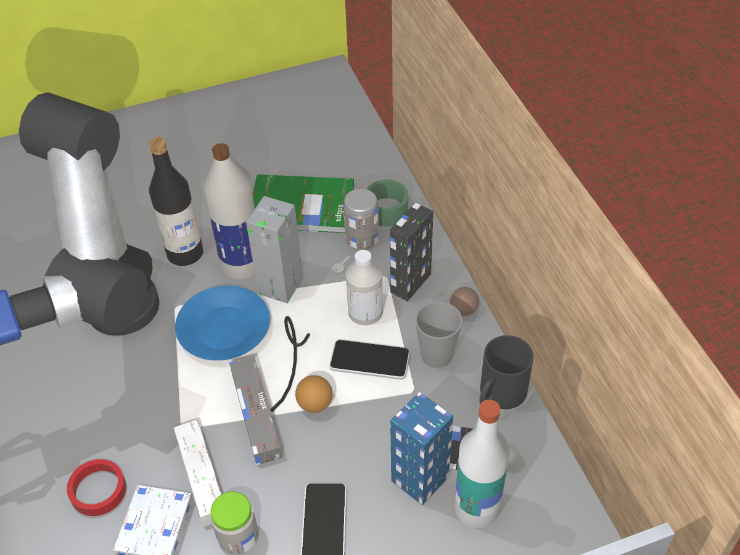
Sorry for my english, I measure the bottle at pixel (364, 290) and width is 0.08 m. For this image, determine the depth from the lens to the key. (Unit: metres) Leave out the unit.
2.42

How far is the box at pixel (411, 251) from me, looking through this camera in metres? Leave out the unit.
2.22

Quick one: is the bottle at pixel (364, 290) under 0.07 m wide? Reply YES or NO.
NO

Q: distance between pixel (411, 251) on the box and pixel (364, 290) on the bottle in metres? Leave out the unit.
0.14

